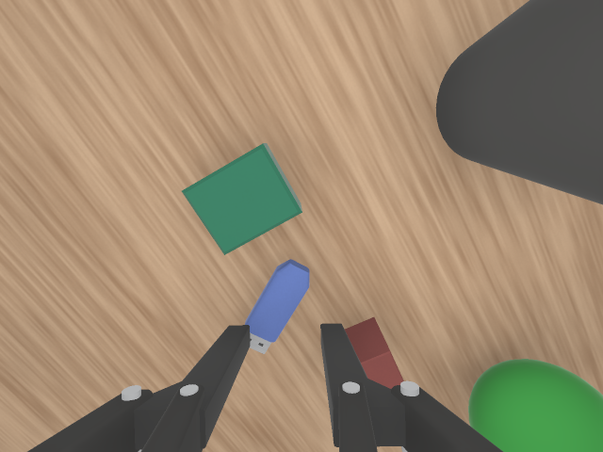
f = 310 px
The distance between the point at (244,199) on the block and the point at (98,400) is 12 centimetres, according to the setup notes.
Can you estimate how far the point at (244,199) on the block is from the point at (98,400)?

12 centimetres

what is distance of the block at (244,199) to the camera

9.8 centimetres

